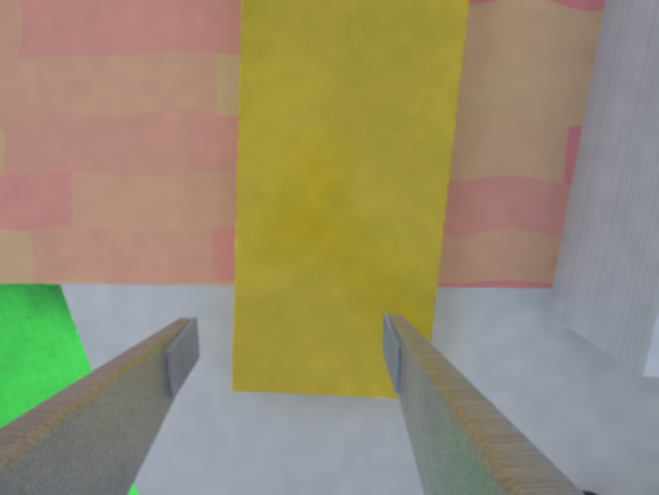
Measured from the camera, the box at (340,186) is 8.9 inches away.
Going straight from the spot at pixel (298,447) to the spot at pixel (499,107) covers 9.4 inches.
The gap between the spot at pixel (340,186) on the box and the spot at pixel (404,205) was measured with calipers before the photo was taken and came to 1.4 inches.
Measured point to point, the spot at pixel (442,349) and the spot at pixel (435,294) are 2.1 inches apart.
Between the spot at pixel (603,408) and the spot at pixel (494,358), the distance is 3.3 inches.
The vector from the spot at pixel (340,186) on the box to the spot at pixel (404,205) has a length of 1.4 inches.
